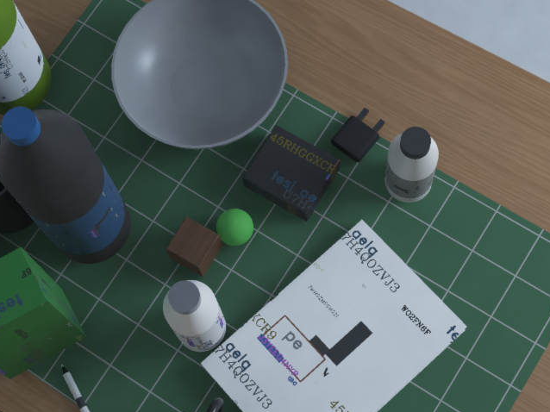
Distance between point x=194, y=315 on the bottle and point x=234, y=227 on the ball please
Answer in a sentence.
Between point x=194, y=315 on the bottle and point x=234, y=227 on the ball, the distance is 146 millimeters.

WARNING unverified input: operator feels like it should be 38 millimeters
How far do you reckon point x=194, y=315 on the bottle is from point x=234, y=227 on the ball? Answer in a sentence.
The distance from point x=194, y=315 on the bottle to point x=234, y=227 on the ball is 146 millimeters.

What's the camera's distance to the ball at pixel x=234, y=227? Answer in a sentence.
The camera depth at the ball at pixel x=234, y=227 is 1231 millimeters.

